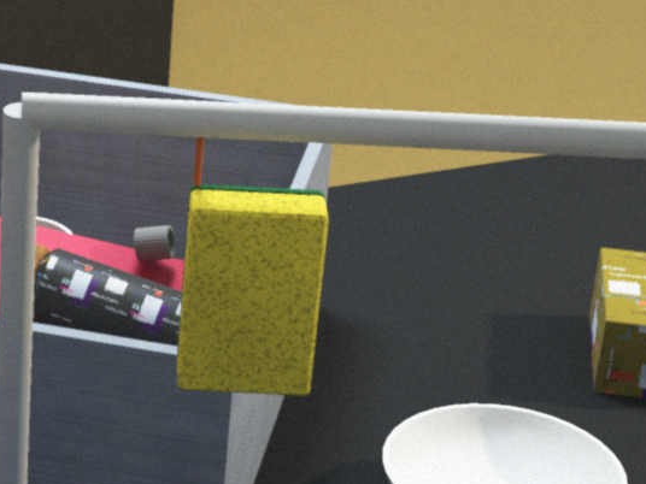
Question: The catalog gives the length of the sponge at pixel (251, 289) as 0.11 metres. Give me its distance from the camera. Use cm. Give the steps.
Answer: Actual size ≈ 11.0 cm (given)
Edges: (244, 391), (260, 188)
Size in the image = √((260 - 244)² + (391 - 188)²) = 204 px
Focal length ≈ 2280 px
Distance = focal length · actual size / size in the image = 2280 · 11.0 / 204 = 122.9 cm
